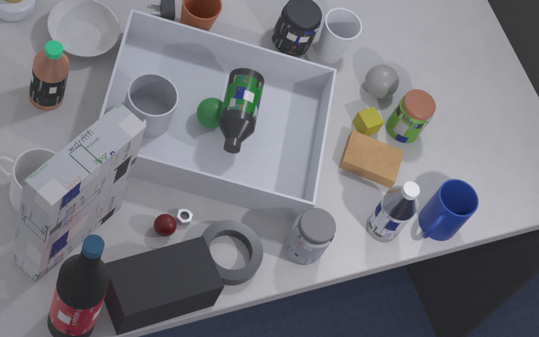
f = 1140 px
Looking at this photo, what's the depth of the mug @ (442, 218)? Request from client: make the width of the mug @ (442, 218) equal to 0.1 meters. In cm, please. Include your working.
Actual size ≈ 7.5 cm
Edges: (431, 198), (462, 225)
Size in pixels = √((462 - 431)² + (225 - 198)²) = 41 px
Distance from the camera = focal length × actual size / size in pixels = 1140 × 7.5 / 41 = 208.5 cm
